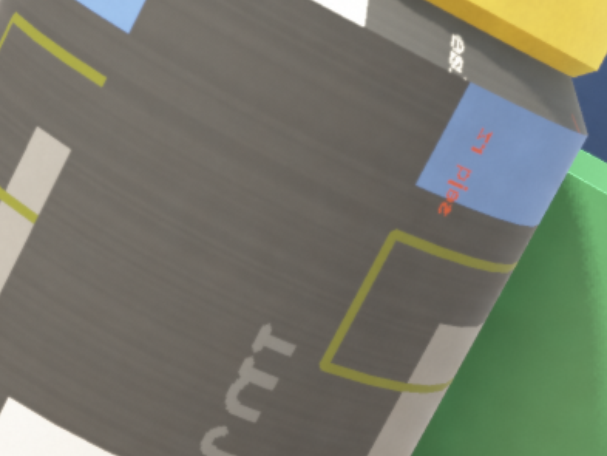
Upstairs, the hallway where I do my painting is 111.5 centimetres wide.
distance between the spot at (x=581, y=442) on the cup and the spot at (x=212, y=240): 8.9 centimetres
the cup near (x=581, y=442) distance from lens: 23.9 centimetres
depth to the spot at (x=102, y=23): 17.3 centimetres
